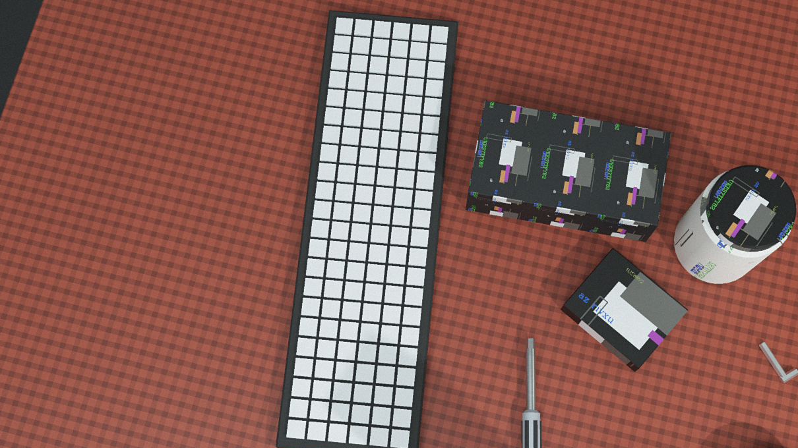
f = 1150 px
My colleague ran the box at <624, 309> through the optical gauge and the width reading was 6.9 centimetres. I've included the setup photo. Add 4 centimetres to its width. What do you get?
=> It works out to 10.9 centimetres.
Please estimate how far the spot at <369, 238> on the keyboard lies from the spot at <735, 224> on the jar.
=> Between the spot at <369, 238> on the keyboard and the spot at <735, 224> on the jar, the distance is 25.9 centimetres.
